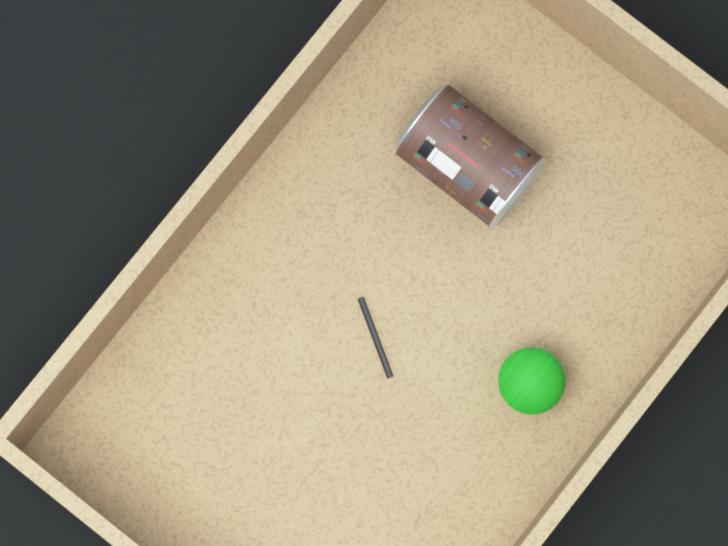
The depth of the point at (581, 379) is 2.1 metres.
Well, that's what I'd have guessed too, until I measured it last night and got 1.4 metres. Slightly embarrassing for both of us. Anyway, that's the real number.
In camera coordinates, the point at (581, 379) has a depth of 1.4 metres.
